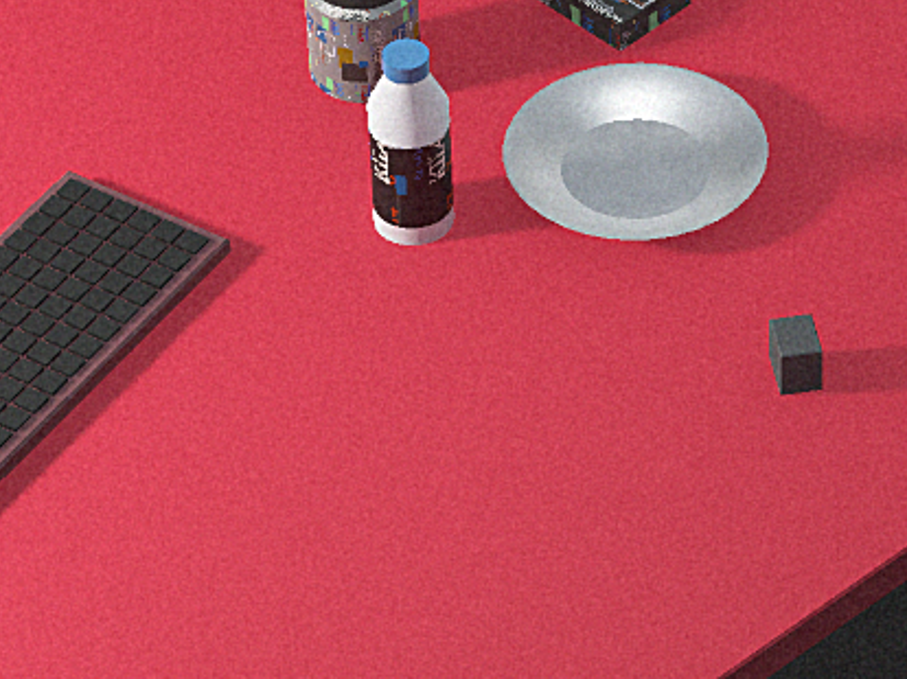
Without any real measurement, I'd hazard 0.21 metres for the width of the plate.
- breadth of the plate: 0.17 metres.
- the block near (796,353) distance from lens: 3.45 metres.
